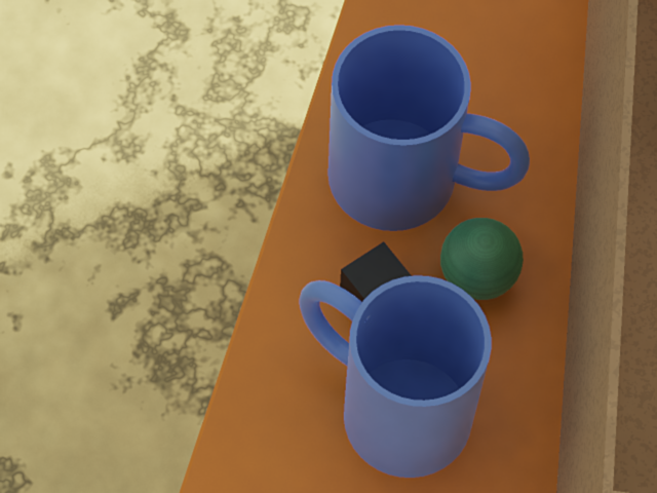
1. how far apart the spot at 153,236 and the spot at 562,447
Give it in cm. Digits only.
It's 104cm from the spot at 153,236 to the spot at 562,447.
104
